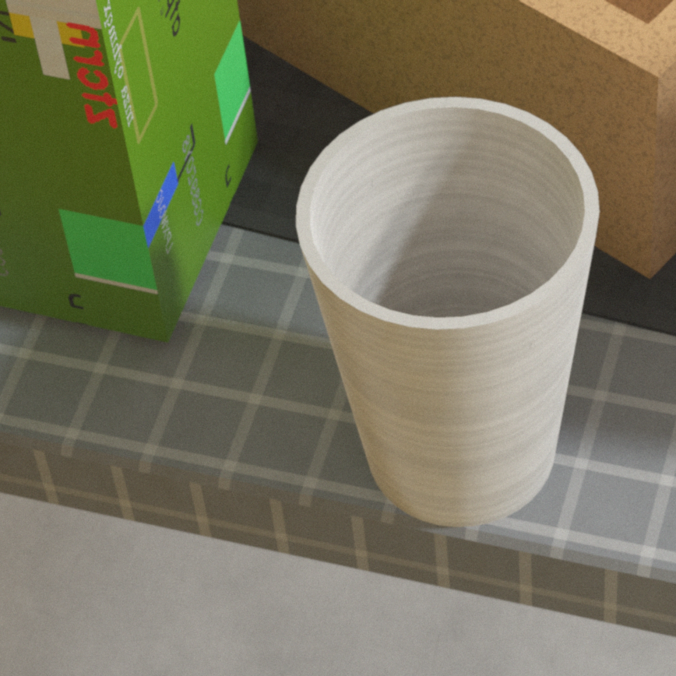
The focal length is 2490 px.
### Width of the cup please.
61 millimetres

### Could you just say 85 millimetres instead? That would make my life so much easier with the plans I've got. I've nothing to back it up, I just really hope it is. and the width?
61 millimetres

